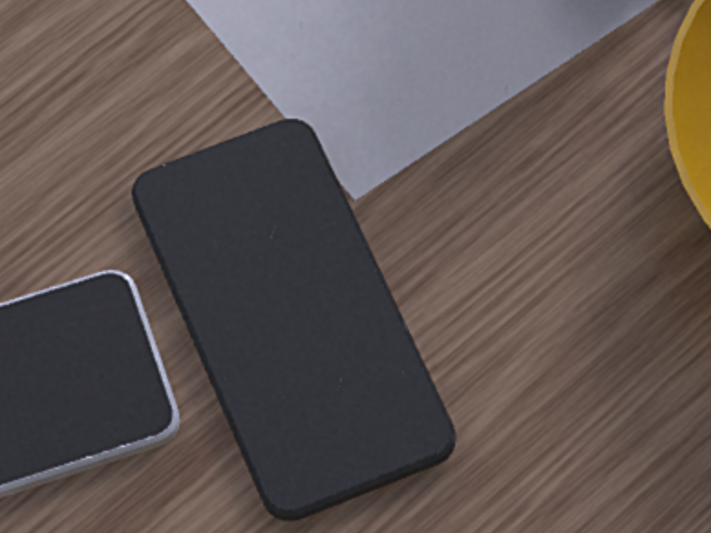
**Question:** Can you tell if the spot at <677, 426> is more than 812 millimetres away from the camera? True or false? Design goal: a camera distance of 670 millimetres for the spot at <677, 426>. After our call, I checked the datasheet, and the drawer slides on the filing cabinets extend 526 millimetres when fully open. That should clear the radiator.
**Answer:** True.

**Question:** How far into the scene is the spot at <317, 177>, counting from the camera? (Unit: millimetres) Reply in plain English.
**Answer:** Depth: 1214 millimetres.

